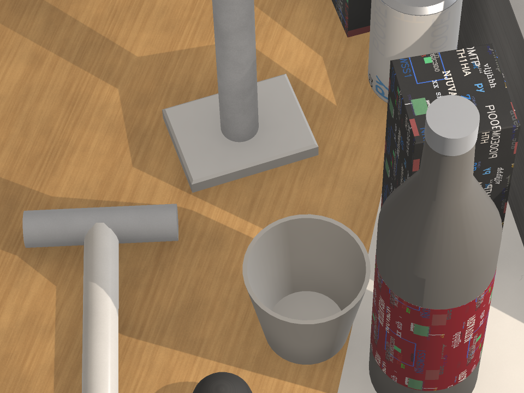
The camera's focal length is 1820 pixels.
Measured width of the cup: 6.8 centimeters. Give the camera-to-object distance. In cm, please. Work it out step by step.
True span: about 6.8 cm (your figure)
Endpoints: (243, 263), (358, 308)
Apparent span = sqrt((358 - 243)^2 + (308 - 263)^2) = 123 px
Distance = focal length * true span / apparent span = 1820 * 6.8 / 123 = 100.6 cm
